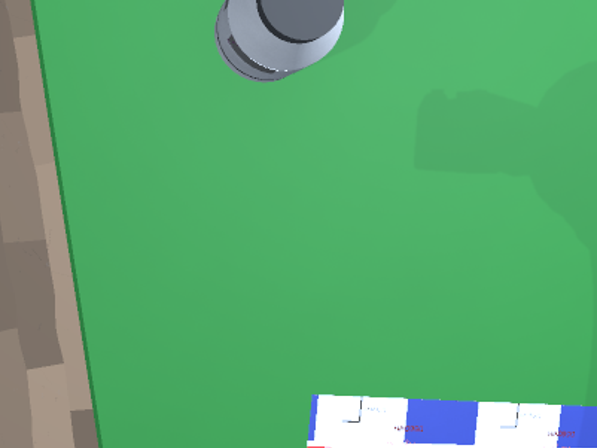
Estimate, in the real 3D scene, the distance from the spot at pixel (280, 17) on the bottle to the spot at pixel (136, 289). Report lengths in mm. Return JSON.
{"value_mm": 171}

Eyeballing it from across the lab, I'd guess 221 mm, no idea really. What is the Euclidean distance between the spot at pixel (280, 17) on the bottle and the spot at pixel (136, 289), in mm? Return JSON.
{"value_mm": 171}

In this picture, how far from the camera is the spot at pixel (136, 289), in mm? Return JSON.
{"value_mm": 490}

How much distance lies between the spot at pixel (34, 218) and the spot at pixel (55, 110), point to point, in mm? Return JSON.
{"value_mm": 665}

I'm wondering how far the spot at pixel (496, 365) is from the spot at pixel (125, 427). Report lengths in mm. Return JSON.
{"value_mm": 184}

